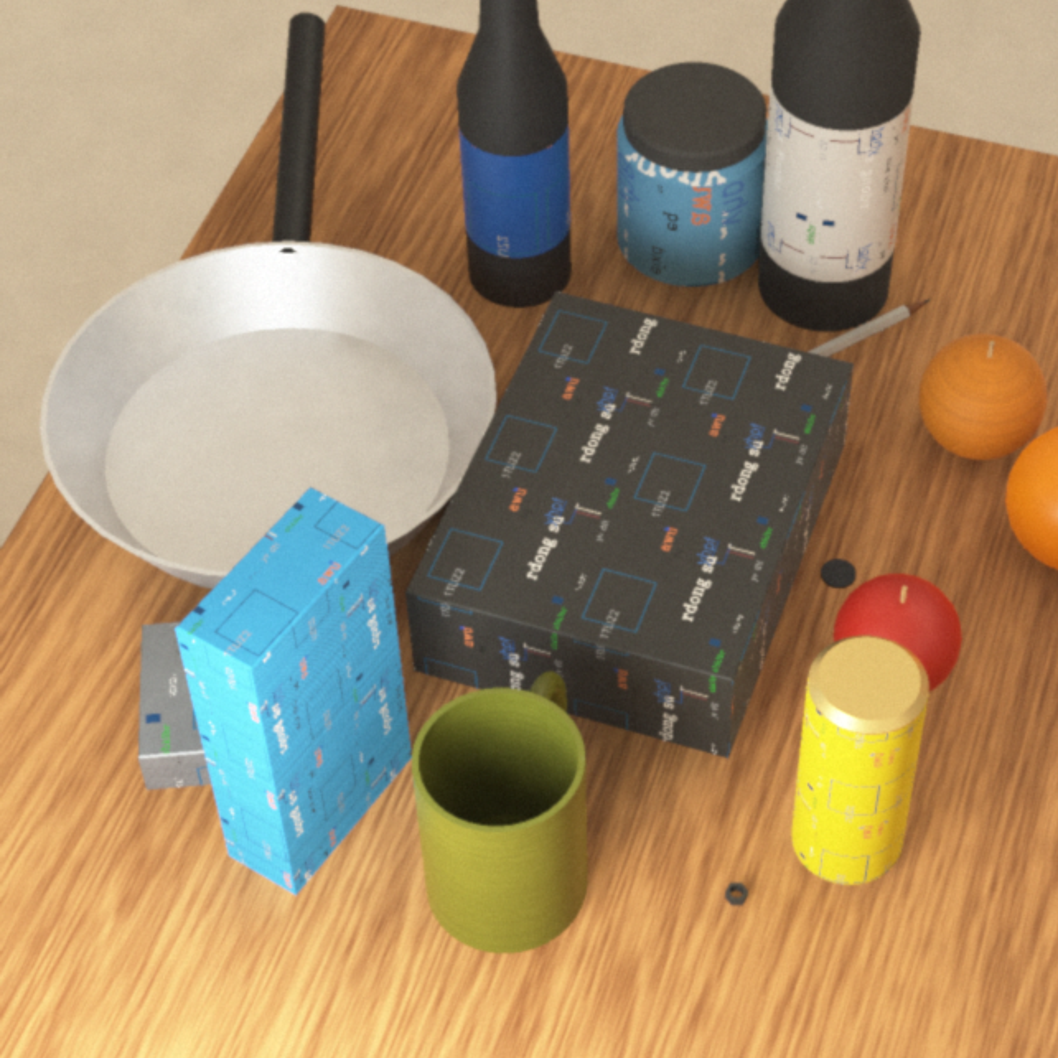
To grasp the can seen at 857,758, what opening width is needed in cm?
5.2 cm
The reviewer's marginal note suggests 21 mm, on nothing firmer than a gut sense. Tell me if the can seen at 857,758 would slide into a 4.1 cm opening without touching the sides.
no
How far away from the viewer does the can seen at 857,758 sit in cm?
105.4 cm
